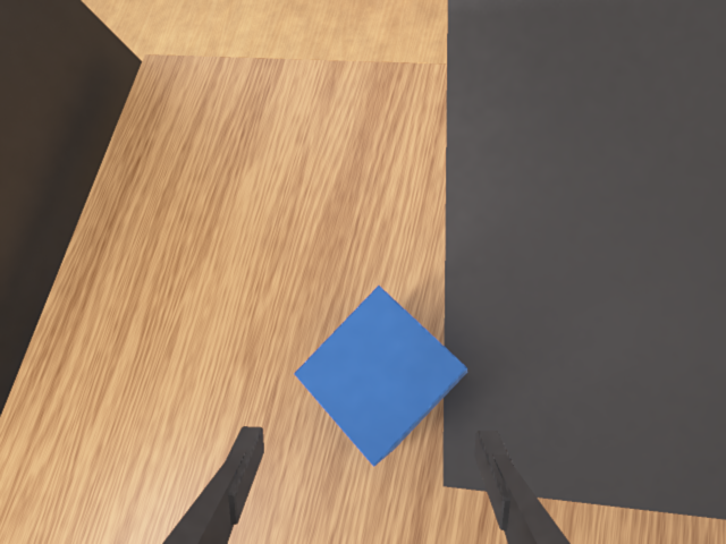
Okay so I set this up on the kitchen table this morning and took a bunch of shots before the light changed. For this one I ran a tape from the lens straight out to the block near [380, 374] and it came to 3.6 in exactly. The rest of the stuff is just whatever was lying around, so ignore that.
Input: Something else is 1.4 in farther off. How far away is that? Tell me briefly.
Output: That comes to 5 in.
